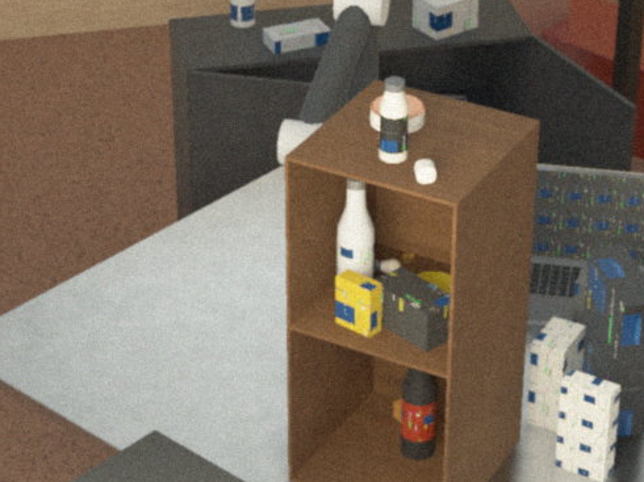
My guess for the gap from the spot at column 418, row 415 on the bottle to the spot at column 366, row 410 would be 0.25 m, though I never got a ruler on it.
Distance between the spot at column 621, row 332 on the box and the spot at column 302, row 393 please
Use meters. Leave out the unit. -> 0.55
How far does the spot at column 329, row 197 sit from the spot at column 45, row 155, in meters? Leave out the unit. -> 3.15
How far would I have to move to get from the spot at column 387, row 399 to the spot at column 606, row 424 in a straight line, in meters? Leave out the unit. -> 0.44
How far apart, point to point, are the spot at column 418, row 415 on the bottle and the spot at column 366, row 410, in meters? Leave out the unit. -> 0.19
